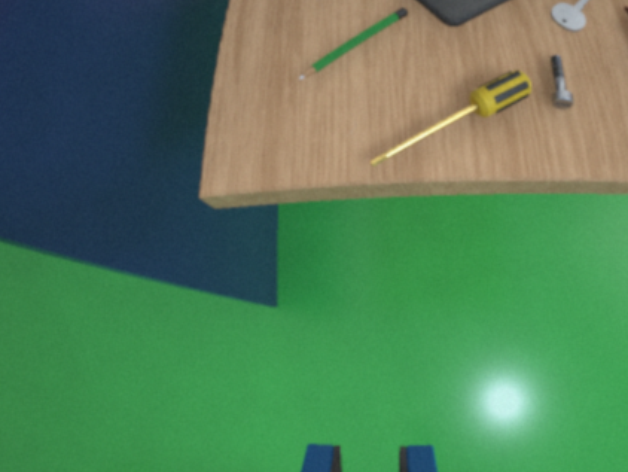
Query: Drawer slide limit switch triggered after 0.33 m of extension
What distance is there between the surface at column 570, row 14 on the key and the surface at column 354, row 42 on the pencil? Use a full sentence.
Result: The Euclidean distance from the surface at column 570, row 14 on the key to the surface at column 354, row 42 on the pencil measures 0.172 m.
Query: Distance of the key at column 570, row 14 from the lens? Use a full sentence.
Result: The distance between the lens and the key at column 570, row 14 is 0.252 m.
